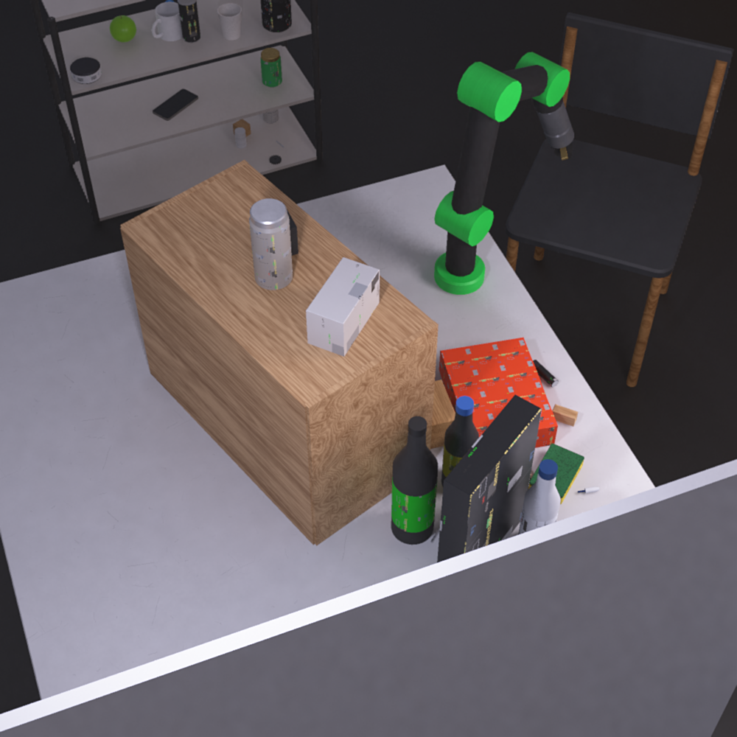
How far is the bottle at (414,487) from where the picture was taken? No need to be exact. 2.1m from the camera.
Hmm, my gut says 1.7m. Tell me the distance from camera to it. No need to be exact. Somewhere near 2.1m.
